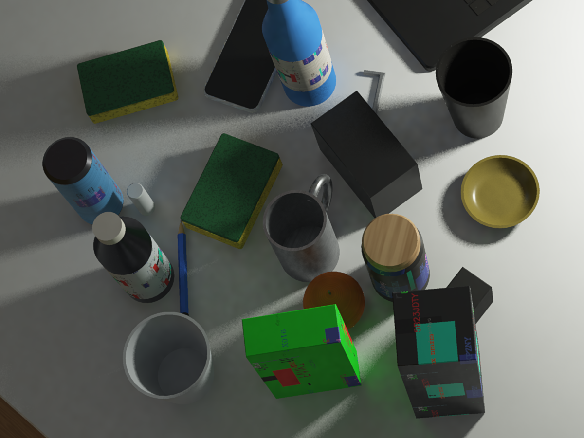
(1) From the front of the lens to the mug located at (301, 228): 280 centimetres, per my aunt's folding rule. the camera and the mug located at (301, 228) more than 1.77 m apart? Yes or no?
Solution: yes
